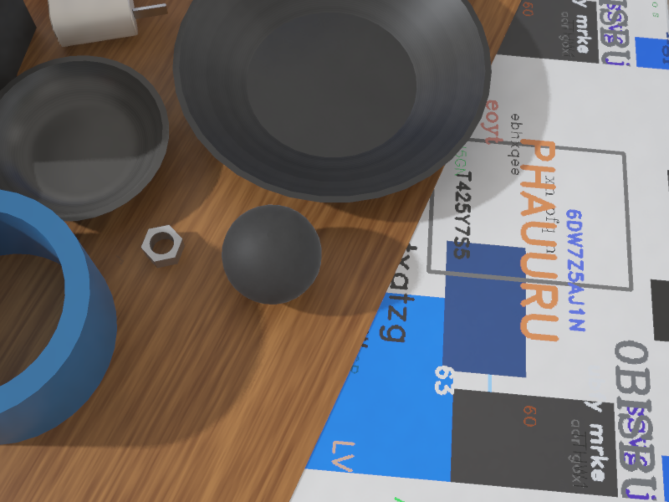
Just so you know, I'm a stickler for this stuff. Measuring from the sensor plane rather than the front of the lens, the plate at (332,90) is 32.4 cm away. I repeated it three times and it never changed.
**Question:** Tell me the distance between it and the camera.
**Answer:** 32.4 cm.

